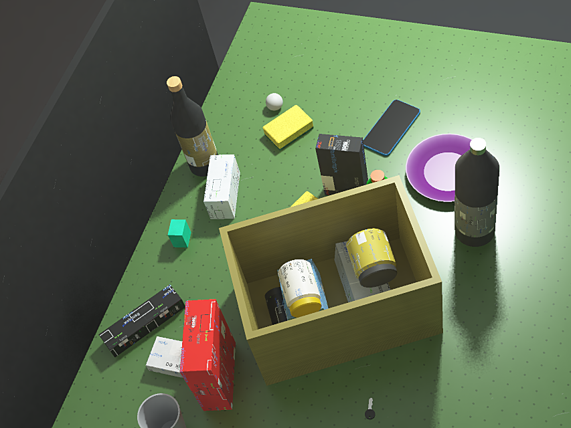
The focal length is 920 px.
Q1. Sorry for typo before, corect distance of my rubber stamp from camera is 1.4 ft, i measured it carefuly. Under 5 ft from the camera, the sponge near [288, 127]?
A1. no

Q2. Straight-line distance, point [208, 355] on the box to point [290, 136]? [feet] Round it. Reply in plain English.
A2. The straight-line distance between point [208, 355] on the box and point [290, 136] is 2 ft.

